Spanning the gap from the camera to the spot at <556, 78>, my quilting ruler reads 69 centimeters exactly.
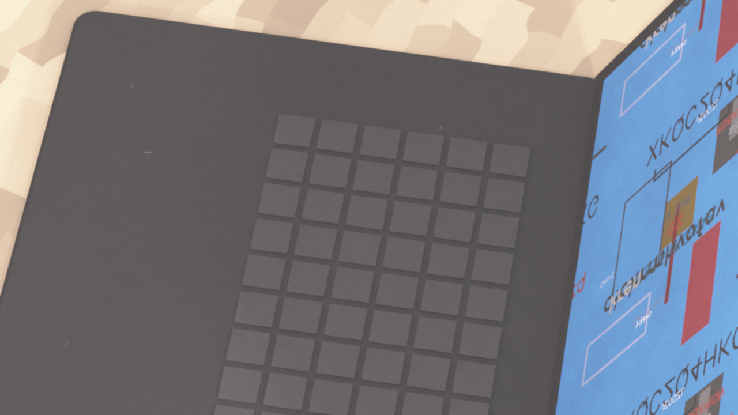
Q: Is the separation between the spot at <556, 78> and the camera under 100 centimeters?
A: yes
